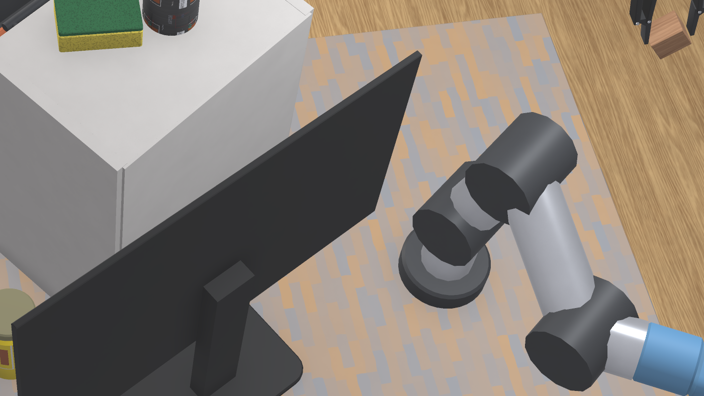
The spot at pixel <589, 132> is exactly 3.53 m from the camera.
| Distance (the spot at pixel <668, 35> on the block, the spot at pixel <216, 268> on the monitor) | 0.7 m. |
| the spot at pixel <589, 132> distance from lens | 3.53 m. |
